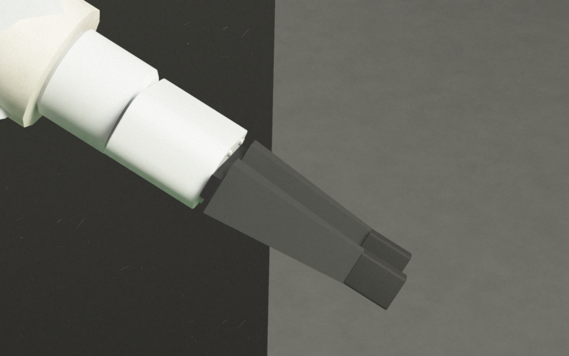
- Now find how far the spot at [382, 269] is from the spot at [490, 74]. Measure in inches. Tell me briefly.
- About 101.7 in apart.
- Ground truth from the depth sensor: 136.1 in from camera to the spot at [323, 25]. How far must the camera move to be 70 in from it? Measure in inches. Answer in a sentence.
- That would be 66.1 in.
